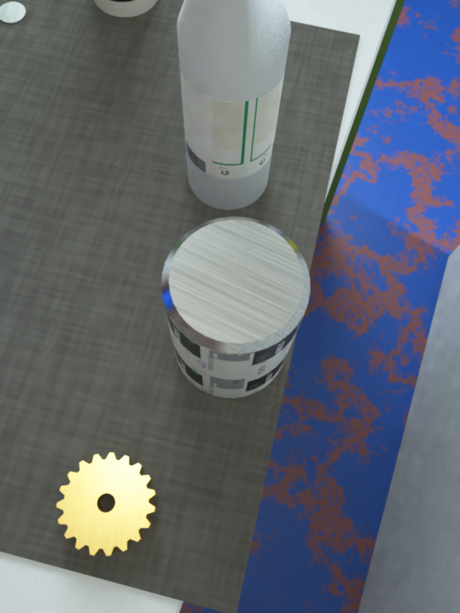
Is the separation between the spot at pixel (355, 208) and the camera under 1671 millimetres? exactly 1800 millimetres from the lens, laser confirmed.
no
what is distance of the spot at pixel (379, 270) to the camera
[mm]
1726
